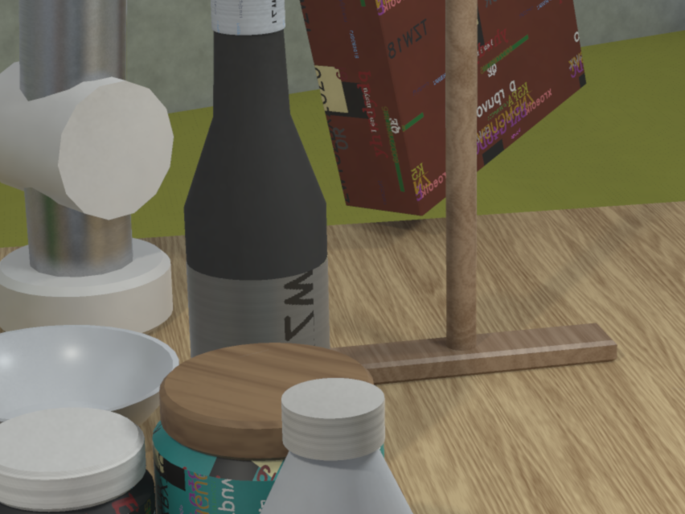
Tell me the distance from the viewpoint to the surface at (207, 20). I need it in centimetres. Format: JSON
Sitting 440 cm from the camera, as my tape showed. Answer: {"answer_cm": 440}
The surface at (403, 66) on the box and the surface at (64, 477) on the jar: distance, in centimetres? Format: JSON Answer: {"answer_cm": 50.9}
